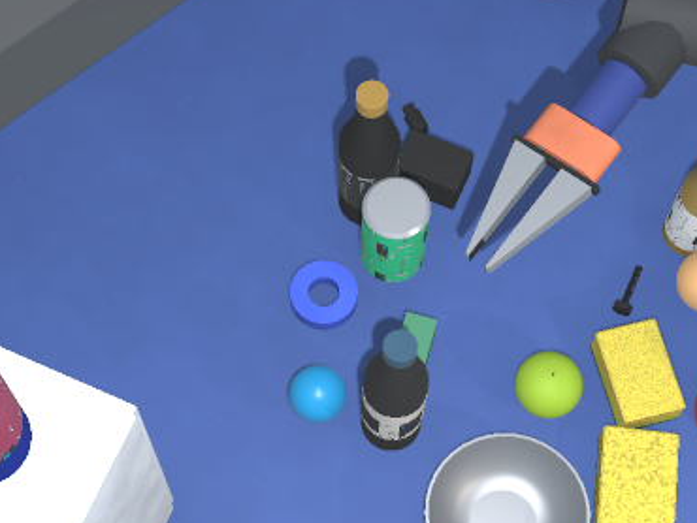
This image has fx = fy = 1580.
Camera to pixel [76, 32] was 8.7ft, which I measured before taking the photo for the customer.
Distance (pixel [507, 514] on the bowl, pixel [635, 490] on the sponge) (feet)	0.4
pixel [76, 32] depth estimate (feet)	8.7
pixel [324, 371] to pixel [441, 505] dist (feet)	0.6
